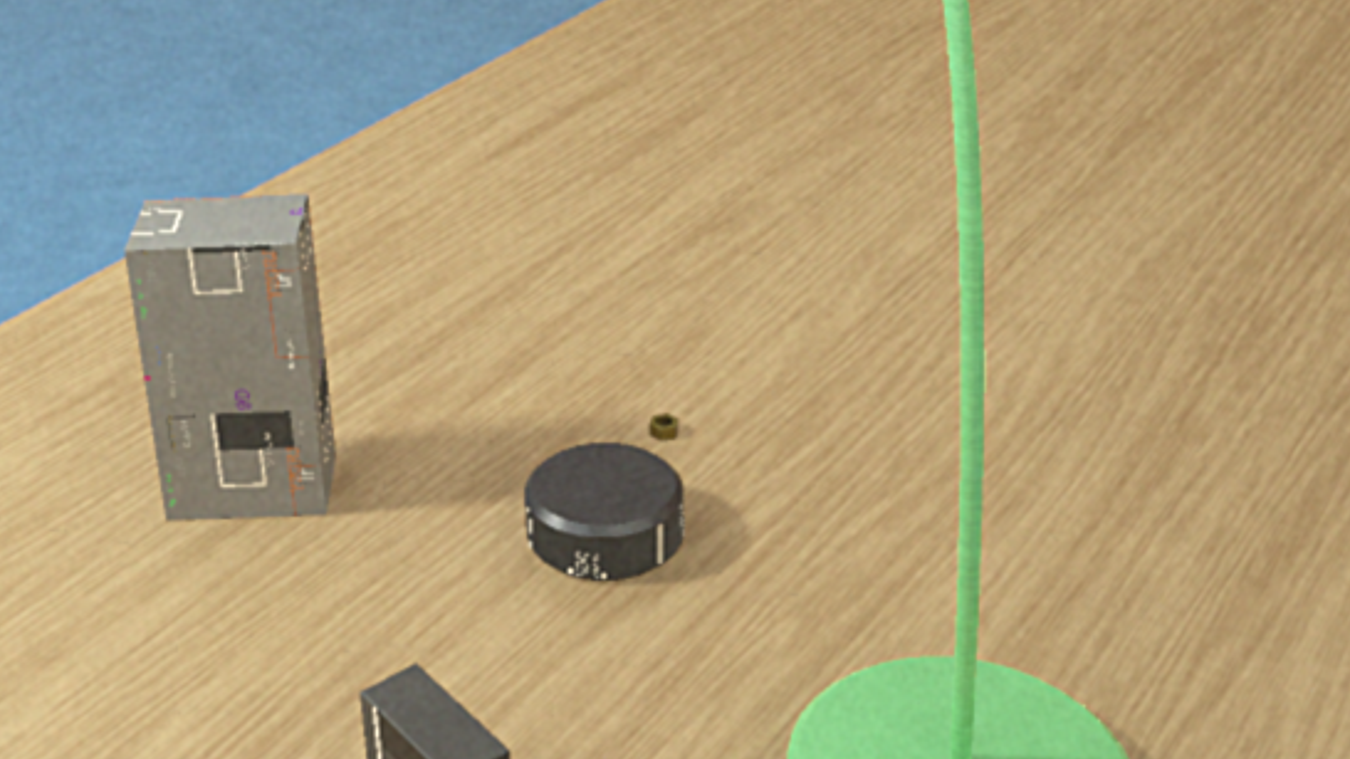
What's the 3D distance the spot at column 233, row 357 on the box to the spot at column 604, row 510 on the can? 213 mm.
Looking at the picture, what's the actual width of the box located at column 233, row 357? 97 mm.
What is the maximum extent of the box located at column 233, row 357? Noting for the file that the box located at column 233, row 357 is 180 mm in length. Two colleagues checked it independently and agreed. 180 mm.
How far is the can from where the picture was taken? 955 mm.
